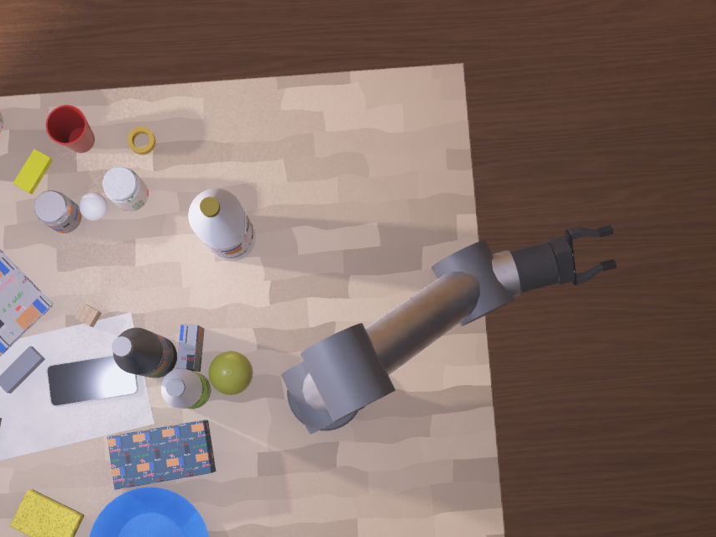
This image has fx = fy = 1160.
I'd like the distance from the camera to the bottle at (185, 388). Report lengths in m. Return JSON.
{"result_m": 1.9}

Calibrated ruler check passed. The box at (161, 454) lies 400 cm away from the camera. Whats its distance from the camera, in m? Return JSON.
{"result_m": 4}

